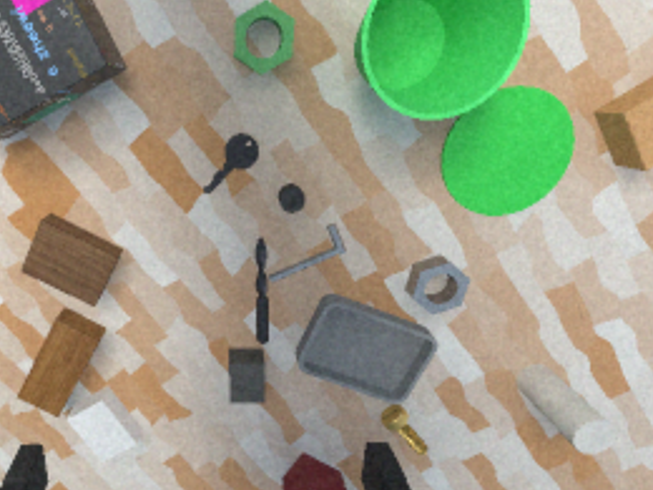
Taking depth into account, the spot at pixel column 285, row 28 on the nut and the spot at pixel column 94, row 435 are 358 mm apart.
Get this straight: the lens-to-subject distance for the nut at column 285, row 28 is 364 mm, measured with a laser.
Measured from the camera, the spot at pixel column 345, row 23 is 390 mm away.
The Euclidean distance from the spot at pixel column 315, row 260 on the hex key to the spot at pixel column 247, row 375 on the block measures 109 mm.
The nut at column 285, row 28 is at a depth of 364 mm.
